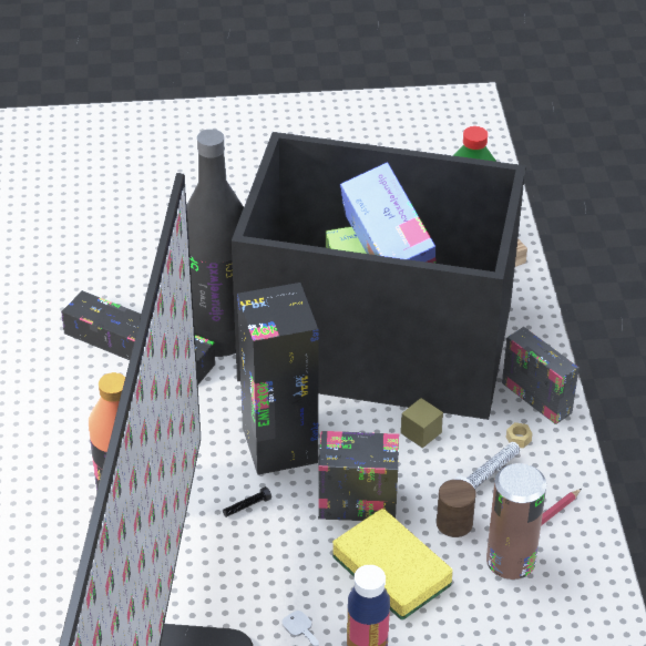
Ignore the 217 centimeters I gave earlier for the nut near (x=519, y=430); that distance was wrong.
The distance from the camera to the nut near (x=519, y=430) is 203 centimeters.
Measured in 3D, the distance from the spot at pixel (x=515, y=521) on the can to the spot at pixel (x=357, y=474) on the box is 18 centimeters.
